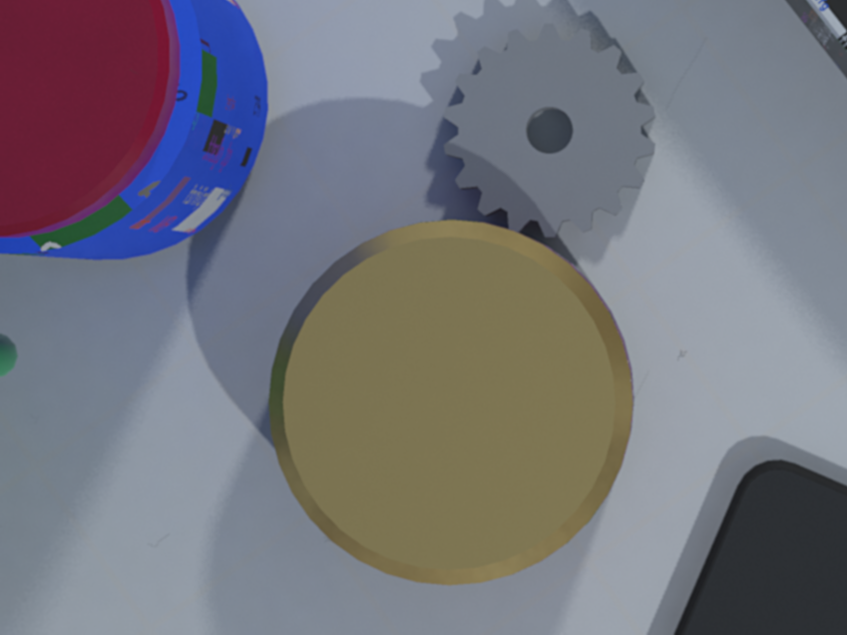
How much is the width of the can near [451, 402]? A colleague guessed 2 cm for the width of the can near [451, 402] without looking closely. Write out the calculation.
Depth ≈ 58.9 cm
Opposite edges: (275, 354), (625, 450)
Size in pixels = √((625 - 275)² + (450 - 354)²) = 363 px
Focal length ≈ 2540 px
True size = depth · size in pixels / focal length = 58.9 · 363 / 2540 = 8.4 cm
